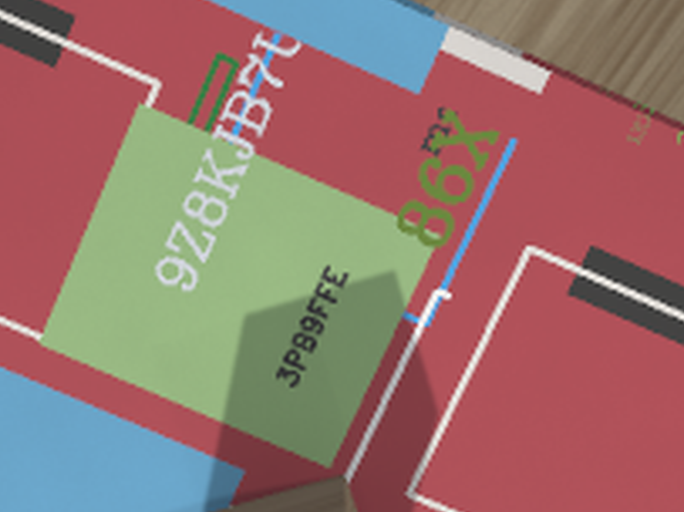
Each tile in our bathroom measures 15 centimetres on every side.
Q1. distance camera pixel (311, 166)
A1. I'd estimate 22.4 centimetres.

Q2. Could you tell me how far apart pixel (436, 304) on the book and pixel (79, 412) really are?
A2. It comes to 5.8 centimetres.

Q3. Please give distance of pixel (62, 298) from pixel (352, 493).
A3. It comes to 5.4 centimetres.

